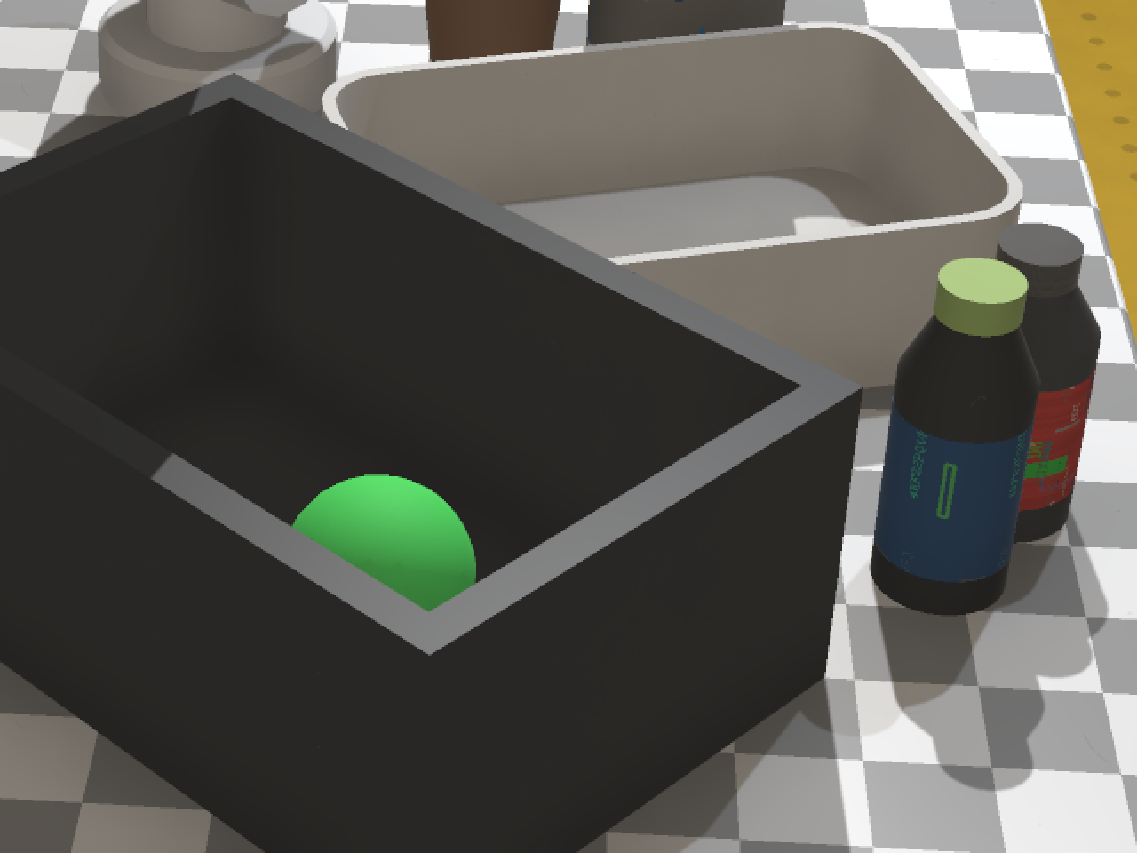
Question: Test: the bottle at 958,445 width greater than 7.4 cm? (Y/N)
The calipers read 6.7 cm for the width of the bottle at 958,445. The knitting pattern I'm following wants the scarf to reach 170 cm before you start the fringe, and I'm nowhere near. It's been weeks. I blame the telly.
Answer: N

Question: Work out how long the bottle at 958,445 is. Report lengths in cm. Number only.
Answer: 18.2

